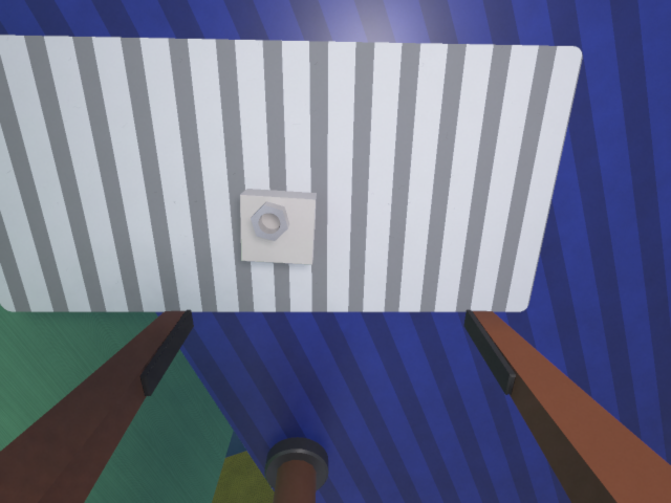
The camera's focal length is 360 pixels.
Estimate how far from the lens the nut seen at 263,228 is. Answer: 0.358 m
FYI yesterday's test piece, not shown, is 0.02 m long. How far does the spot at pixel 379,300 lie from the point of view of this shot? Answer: 0.439 m
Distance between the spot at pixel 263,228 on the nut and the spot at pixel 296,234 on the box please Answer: 0.034 m
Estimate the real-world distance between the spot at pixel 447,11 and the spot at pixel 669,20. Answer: 0.215 m
